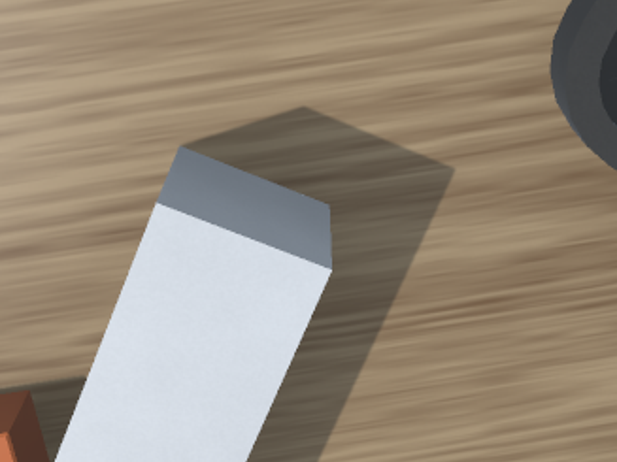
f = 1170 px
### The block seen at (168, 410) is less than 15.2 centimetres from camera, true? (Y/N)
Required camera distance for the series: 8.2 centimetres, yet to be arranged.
N

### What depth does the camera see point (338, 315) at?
26.3 centimetres

